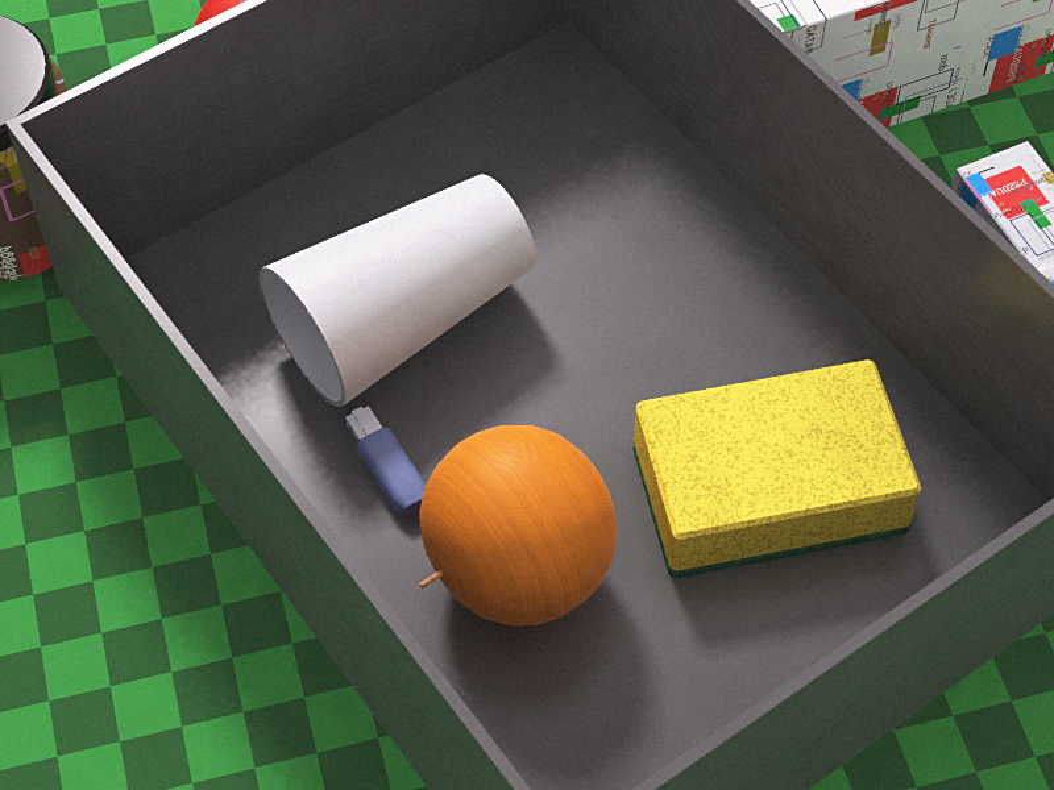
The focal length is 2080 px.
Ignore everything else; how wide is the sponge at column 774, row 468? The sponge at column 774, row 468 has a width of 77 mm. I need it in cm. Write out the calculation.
Actual size ≈ 7.7 cm (your figure)
No estimate is needed, so the answer is 7.7 cm.
